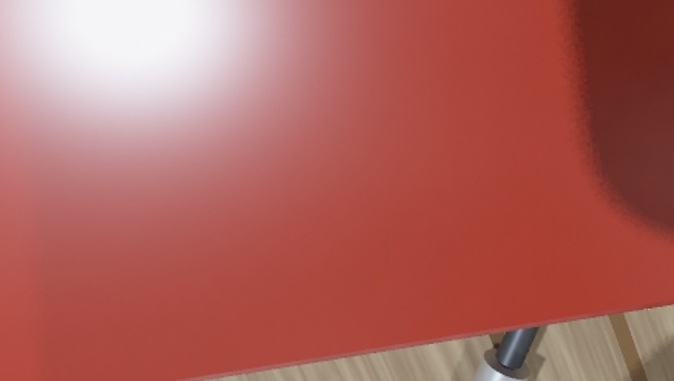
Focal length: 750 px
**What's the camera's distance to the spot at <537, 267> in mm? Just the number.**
33

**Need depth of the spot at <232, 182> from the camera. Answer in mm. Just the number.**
36

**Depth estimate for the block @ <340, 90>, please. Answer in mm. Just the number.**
33

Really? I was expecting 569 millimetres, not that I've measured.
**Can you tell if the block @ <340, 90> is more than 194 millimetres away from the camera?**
no

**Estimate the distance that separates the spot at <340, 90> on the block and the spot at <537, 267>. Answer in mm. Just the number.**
12

